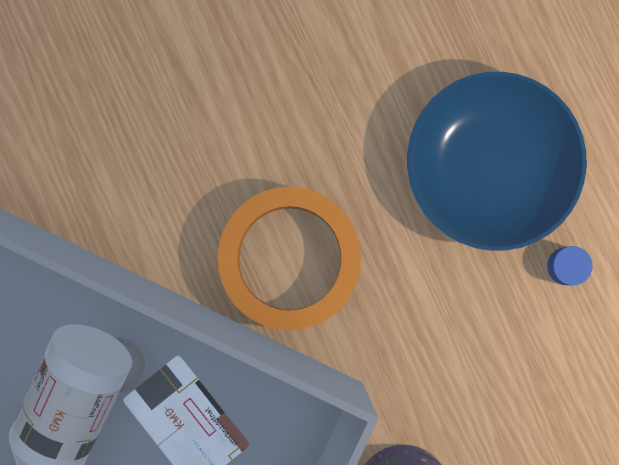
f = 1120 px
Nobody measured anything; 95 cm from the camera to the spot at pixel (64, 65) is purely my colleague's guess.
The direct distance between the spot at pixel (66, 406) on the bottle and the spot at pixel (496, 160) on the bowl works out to 36 cm.
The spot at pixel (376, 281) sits 84 cm from the camera.
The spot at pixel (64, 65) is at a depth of 85 cm.
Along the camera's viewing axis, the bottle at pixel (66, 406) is 74 cm out.
